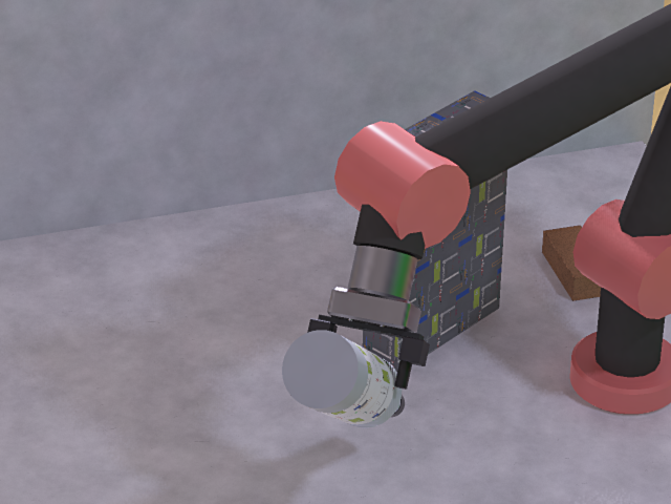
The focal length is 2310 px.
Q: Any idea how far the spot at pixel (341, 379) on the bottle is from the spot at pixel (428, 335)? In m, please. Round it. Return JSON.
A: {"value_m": 0.5}
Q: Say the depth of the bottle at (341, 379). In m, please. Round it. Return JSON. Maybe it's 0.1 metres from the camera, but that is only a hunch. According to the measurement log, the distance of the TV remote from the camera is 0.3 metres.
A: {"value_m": 2.2}
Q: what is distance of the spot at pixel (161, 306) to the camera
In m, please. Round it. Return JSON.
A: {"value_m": 2.8}
